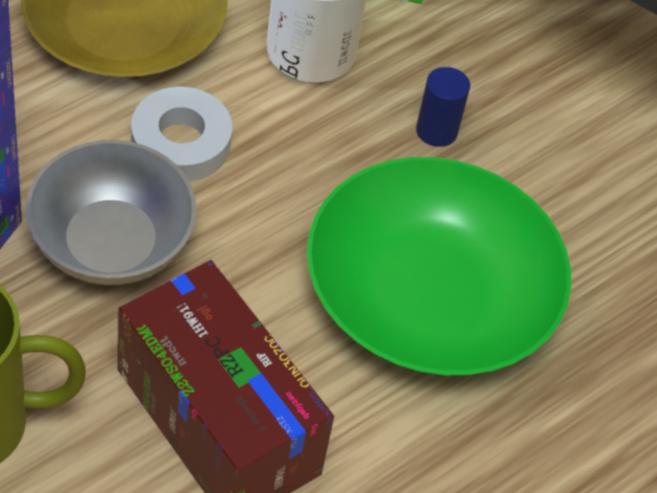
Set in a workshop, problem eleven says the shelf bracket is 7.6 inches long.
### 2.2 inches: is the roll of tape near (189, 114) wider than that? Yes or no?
yes

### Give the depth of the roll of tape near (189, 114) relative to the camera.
45.5 inches

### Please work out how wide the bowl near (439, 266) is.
6.5 inches

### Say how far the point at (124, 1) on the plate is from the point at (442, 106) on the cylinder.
10 inches

